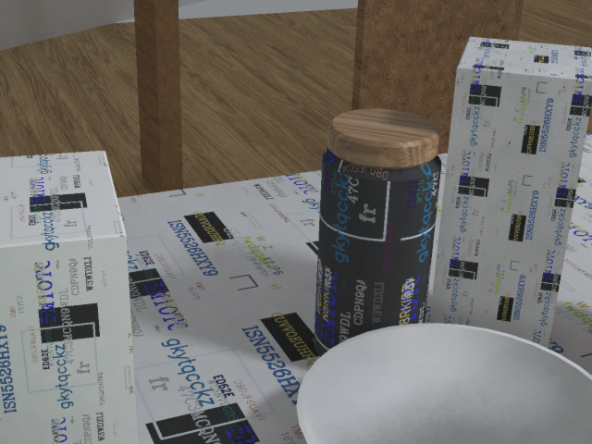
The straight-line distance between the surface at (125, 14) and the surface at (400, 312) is 434.8cm.
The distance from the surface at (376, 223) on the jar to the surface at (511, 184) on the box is 7.7cm.
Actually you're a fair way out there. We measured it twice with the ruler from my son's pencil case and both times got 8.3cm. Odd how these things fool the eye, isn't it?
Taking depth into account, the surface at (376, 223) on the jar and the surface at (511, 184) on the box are 8.3cm apart.
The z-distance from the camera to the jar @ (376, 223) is 53.1cm.
